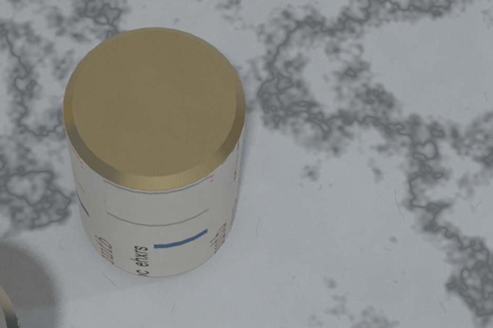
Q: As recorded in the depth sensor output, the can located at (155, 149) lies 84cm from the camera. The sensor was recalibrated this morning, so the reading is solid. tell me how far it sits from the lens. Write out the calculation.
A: Depth ≈ 84.0 cm (as stated)
There's nothing to calculate: the depth is 84.0 cm.
